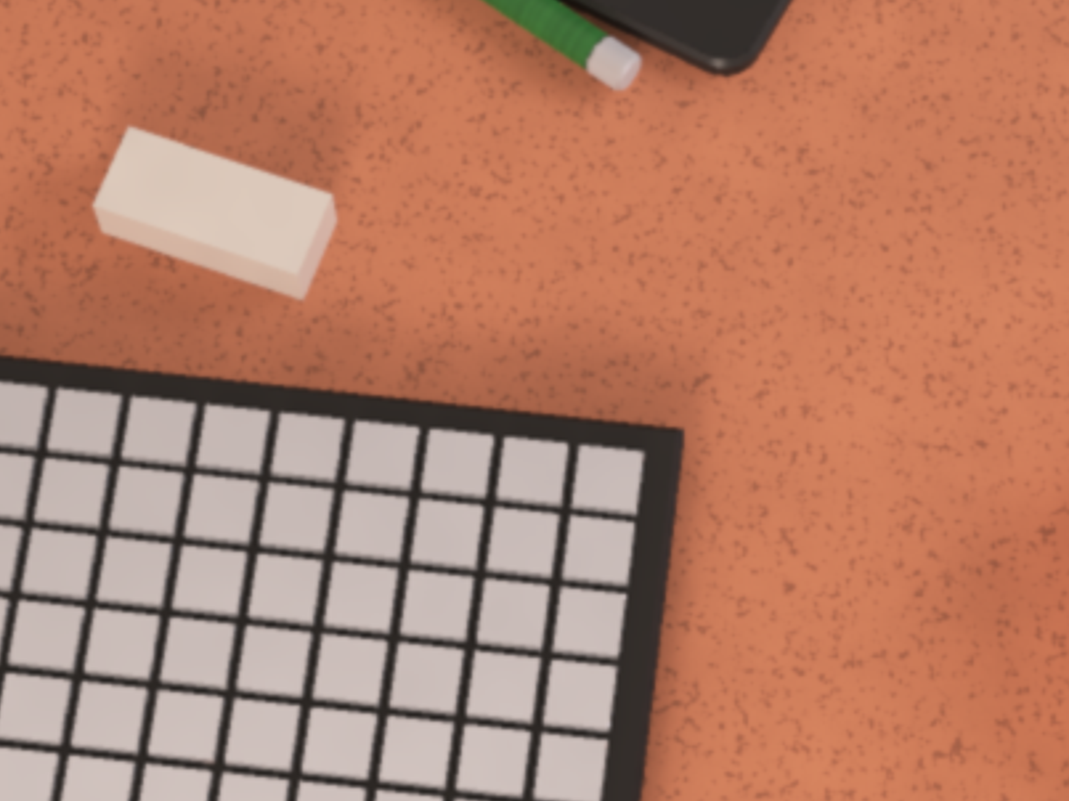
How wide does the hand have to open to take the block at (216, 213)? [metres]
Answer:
About 0.027 m.
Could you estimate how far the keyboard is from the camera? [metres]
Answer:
About 0.908 m.
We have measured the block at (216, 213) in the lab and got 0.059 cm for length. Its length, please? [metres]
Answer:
0.059 cm can't be right. It looks like about 0.059 m.
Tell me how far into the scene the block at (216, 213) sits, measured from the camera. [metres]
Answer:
About 0.944 m.
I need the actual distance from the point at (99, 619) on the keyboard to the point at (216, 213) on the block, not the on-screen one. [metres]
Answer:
About 0.113 m.
